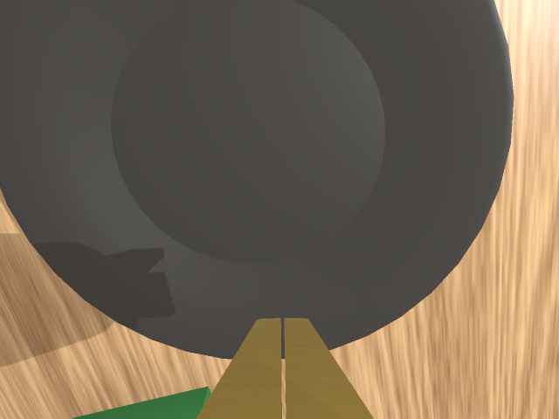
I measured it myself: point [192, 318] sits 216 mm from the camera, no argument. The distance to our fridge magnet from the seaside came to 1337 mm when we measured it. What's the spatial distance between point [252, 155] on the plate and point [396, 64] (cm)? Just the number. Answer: 7.3
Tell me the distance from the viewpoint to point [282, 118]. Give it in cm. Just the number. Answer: 18.8
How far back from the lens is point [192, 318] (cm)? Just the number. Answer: 21.6
